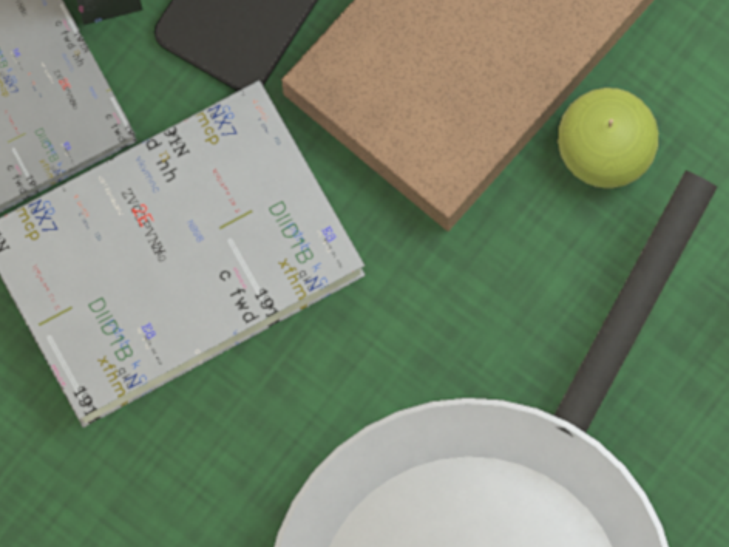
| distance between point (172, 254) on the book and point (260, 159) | 0.08m. |
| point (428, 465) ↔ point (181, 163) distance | 0.24m. |
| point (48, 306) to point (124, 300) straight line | 0.05m. |
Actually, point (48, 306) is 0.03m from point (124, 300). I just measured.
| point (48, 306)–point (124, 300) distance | 0.03m. |
